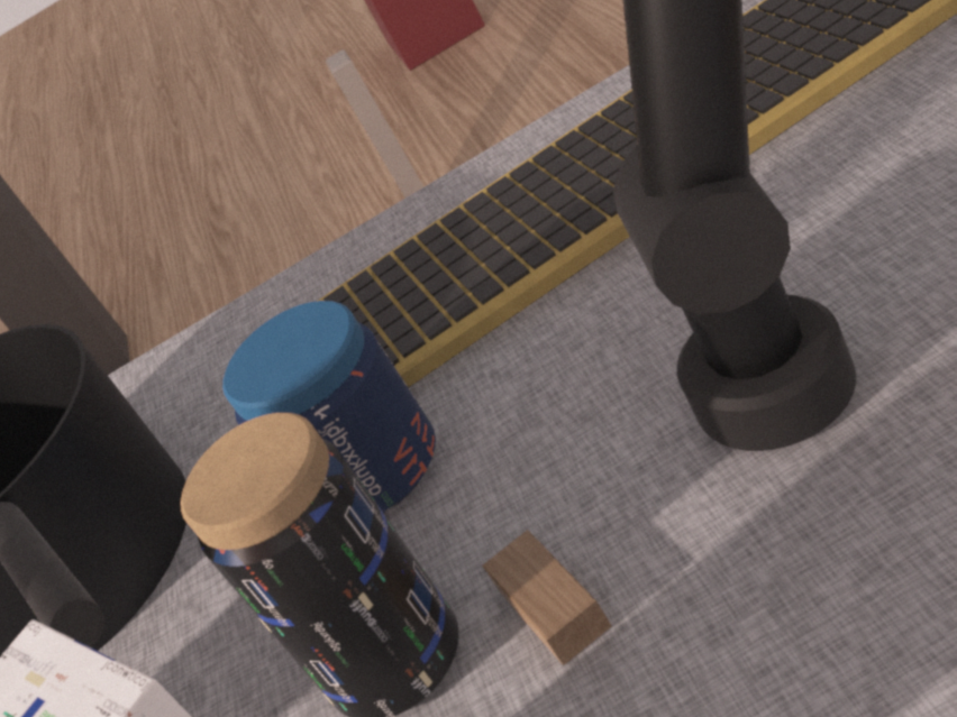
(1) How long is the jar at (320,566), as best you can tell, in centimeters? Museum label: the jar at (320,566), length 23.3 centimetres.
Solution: 23.3
